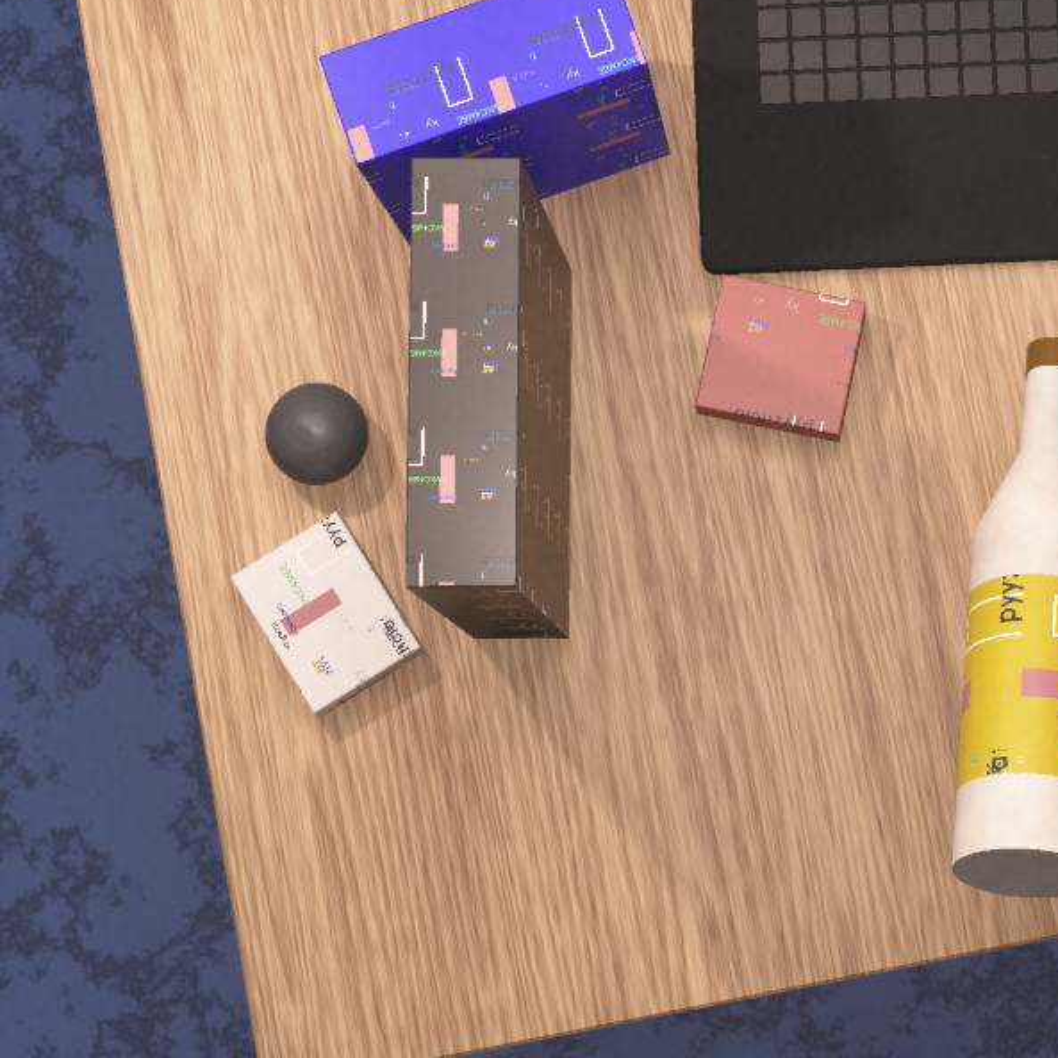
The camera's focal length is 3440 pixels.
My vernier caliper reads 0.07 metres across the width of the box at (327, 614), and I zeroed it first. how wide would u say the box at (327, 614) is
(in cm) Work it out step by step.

Physical span ≈ 7.0 cm (from the question)
No estimate is needed, so the answer is 7.0 cm.
